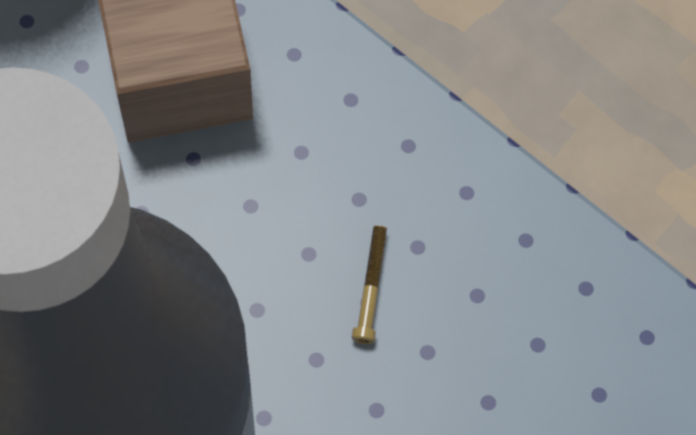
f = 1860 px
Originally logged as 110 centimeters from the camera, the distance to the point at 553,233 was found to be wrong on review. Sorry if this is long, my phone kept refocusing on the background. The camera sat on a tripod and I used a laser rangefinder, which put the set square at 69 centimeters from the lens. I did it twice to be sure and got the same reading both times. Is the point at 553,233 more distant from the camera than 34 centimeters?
yes

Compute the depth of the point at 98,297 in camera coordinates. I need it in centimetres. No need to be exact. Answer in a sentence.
The point at 98,297 sits about 27 centimeters away.

